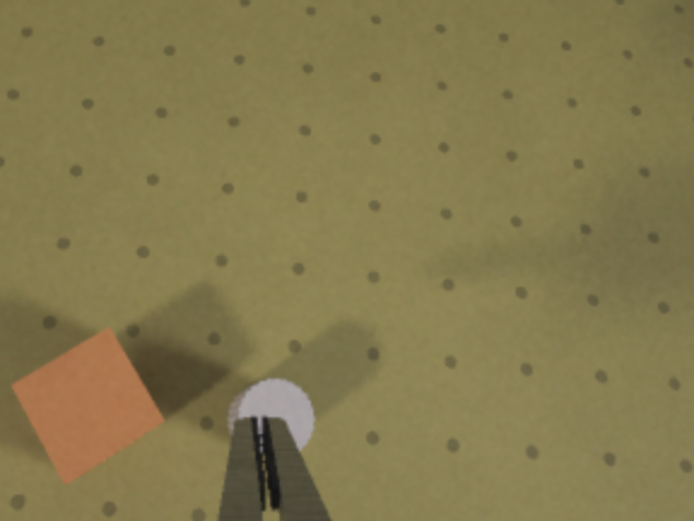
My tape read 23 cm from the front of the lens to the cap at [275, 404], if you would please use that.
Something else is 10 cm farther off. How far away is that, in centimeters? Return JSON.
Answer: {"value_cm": 33}
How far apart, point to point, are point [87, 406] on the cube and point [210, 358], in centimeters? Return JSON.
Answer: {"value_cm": 6.9}
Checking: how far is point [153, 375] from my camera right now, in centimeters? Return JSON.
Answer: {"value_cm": 25.8}
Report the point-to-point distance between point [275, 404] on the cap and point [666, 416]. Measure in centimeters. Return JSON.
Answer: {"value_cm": 20.6}
